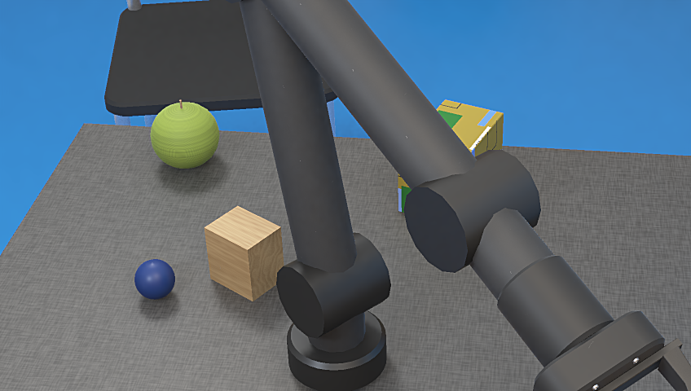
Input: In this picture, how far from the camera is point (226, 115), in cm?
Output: 313.7 cm from the camera.
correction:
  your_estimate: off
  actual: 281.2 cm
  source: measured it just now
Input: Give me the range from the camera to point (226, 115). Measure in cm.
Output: The depth is 281.2 cm.
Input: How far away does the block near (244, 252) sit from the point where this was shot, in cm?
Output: The camera is 107.7 cm from the block near (244, 252).
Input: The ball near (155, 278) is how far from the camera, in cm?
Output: It's 109 cm away.
